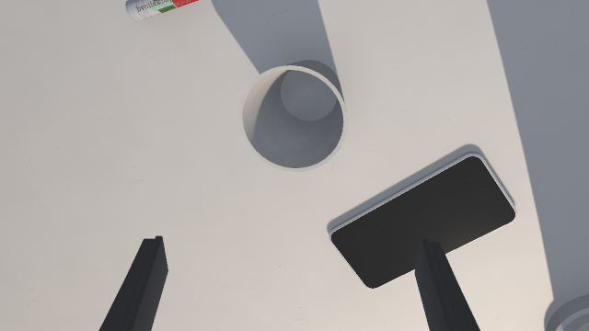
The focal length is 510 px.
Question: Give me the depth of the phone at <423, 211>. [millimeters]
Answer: Roughly 449 millimeters from the viewpoint.

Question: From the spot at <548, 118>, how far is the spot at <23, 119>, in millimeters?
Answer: Just about 477 millimeters.

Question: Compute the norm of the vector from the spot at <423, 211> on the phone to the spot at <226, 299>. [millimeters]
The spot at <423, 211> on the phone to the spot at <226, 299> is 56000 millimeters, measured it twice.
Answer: Roughly 228 millimeters. The 56000 millimeters figure must have the wrong number or unit.

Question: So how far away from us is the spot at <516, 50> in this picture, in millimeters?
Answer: The camera is 393 millimeters from the spot at <516, 50>.

